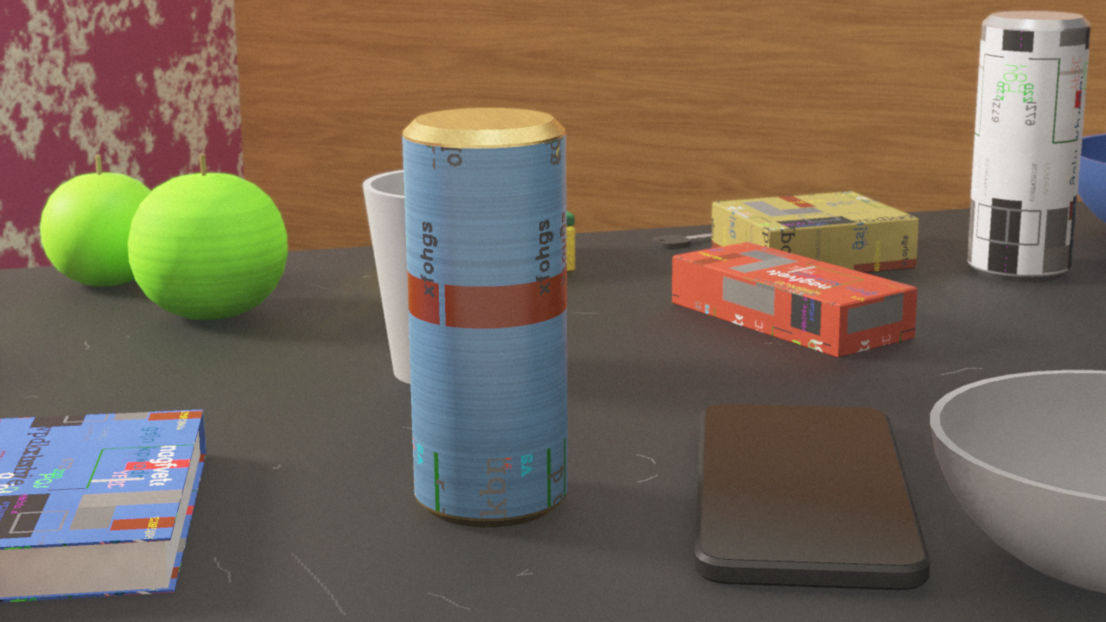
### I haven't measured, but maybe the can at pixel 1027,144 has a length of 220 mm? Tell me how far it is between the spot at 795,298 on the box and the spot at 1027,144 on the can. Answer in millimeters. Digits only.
173

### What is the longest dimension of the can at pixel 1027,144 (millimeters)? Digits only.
136

